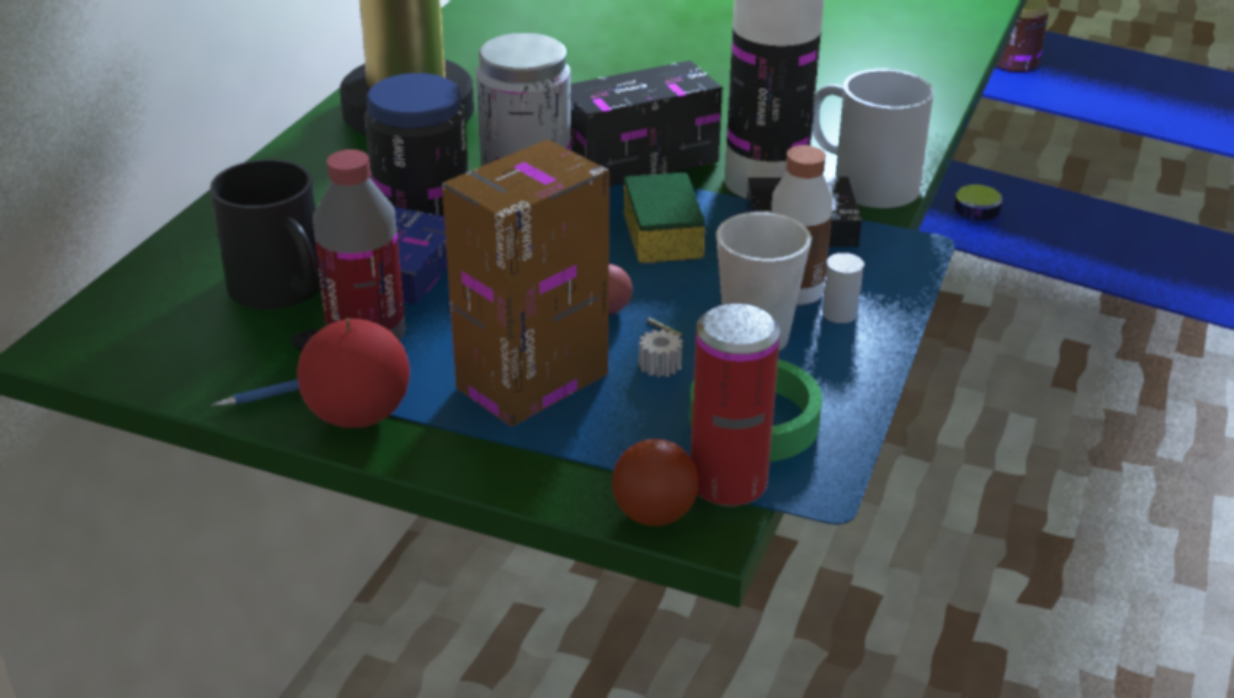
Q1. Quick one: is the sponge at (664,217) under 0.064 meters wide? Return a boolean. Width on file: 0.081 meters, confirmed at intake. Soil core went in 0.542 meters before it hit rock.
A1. false

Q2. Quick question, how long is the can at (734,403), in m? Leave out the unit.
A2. 0.177

